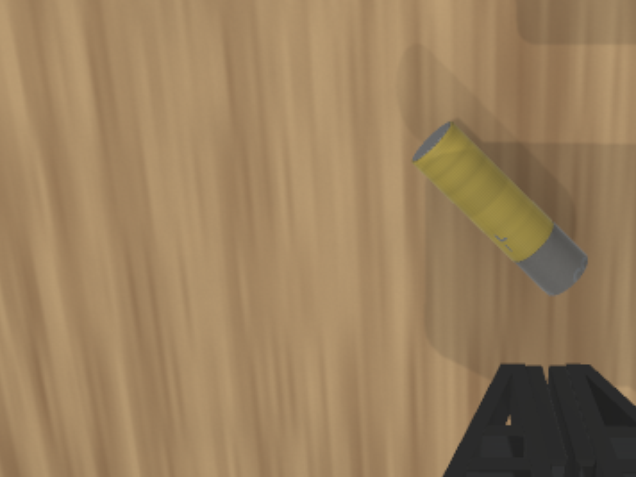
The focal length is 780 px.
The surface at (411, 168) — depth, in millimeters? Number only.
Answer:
198
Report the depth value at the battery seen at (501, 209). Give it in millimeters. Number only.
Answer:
184
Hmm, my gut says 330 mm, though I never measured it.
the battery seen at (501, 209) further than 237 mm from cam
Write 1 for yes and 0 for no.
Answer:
0
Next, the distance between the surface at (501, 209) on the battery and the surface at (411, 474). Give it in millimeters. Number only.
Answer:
92
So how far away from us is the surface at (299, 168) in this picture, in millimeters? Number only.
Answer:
203
